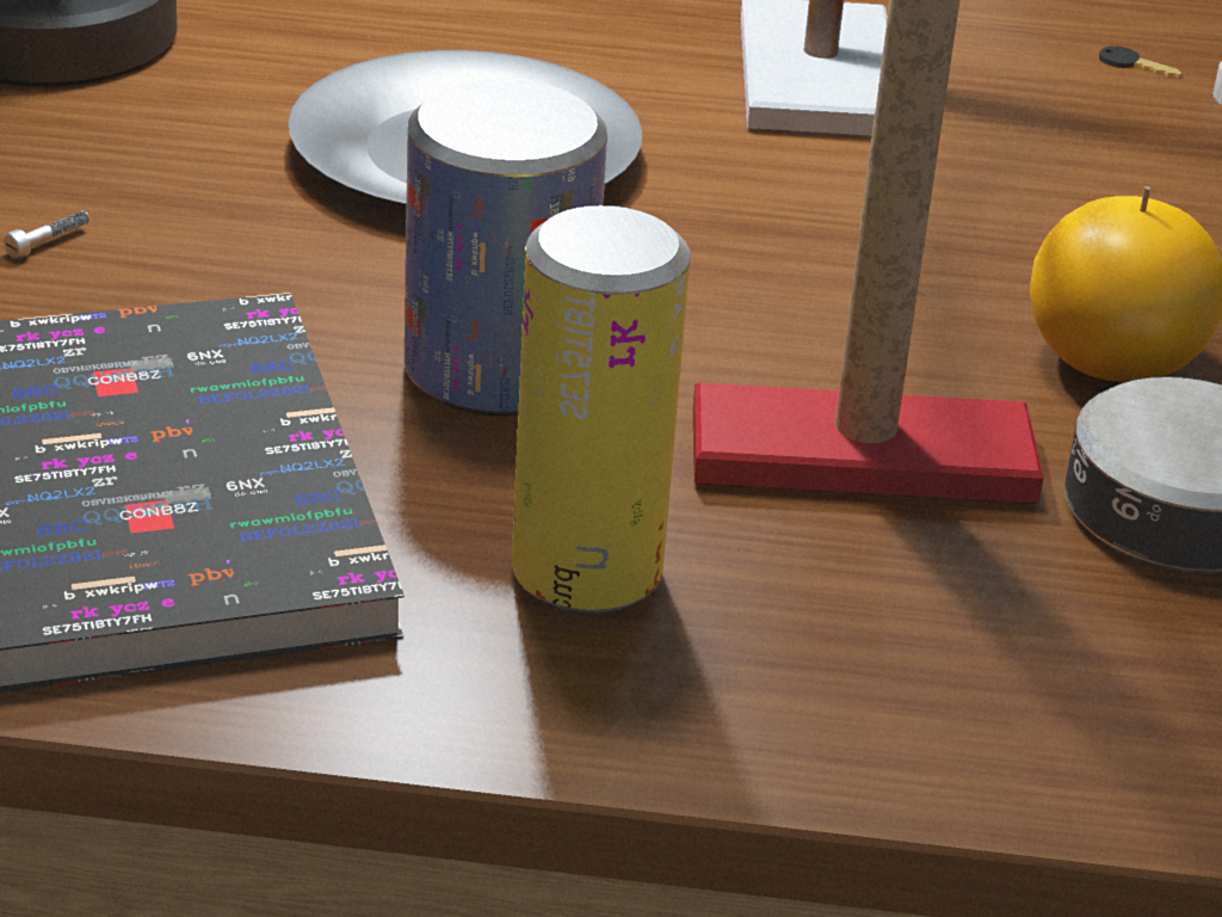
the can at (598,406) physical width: 5 cm
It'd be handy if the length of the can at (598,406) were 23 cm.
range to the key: 127 cm
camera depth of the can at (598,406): 82 cm
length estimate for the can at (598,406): 14 cm
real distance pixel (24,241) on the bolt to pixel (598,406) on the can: 33 cm
